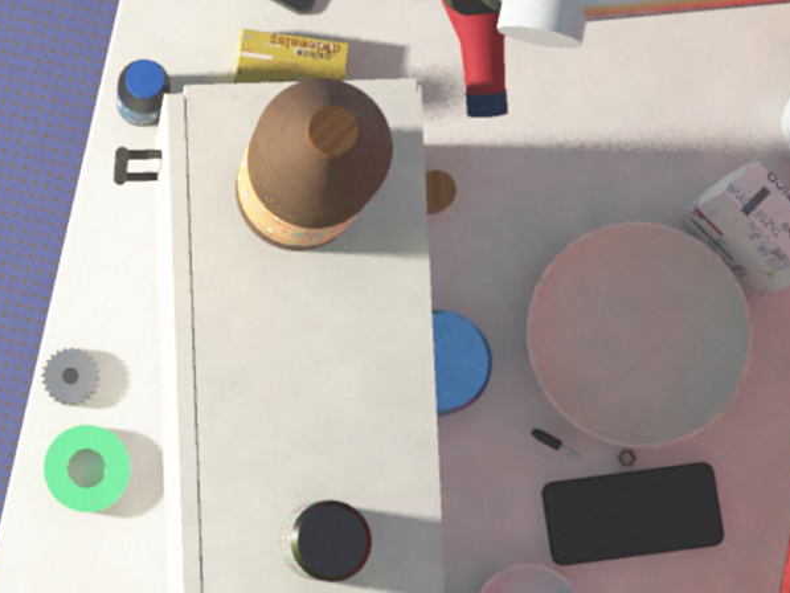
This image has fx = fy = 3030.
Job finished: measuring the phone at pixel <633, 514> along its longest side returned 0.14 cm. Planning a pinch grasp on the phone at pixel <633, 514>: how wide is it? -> 0.07 m
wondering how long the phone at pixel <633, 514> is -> Roughly 0.14 m. The 0.14 cm figure must have the wrong number or unit.
